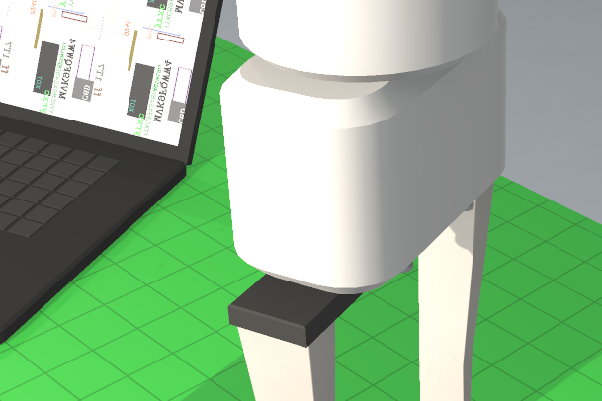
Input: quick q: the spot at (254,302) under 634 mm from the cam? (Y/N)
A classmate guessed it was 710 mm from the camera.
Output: Y
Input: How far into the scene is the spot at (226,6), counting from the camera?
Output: 3001 mm
